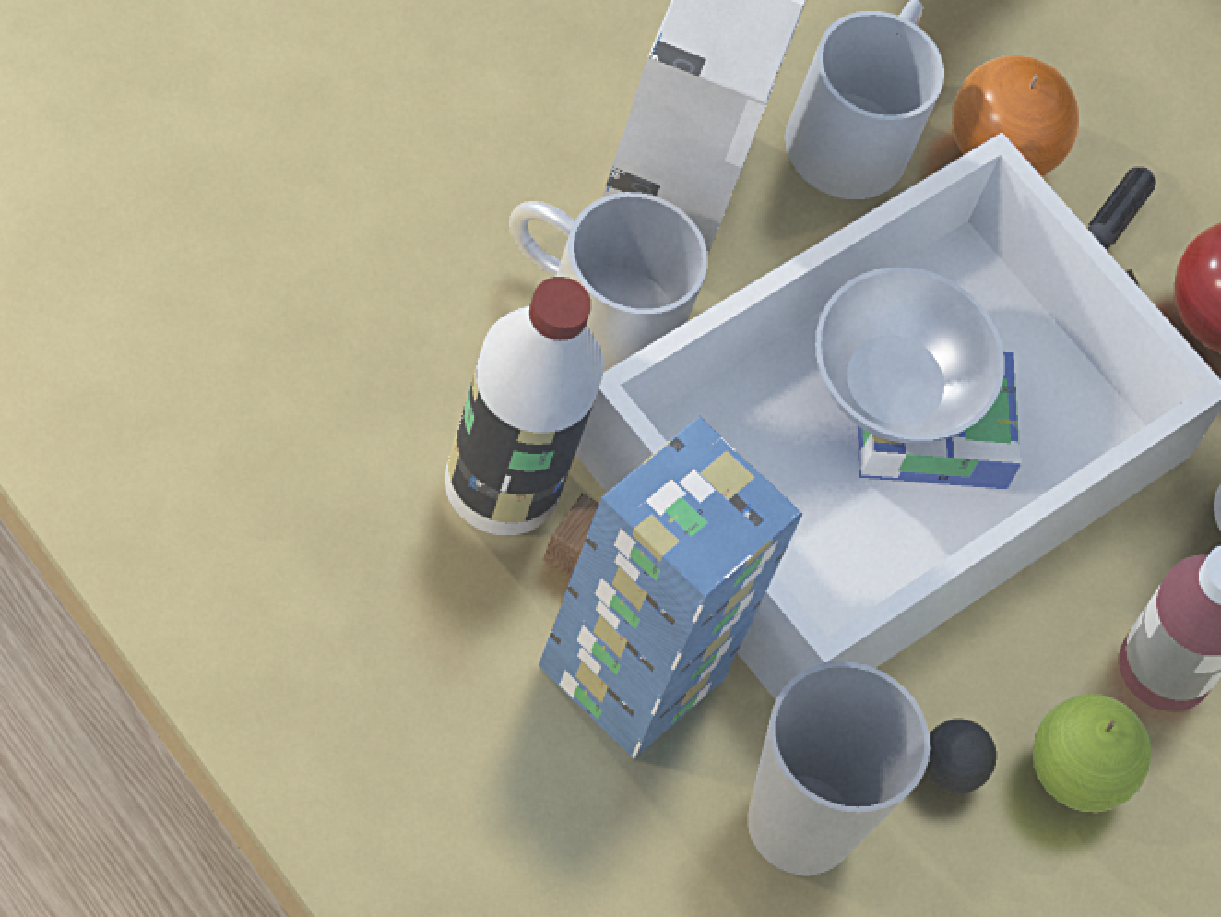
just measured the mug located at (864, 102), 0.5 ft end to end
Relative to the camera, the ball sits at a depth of 9.2 ft.
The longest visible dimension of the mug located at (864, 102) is 0.5 ft.
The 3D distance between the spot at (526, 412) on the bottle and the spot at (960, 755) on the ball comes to 1.3 ft.
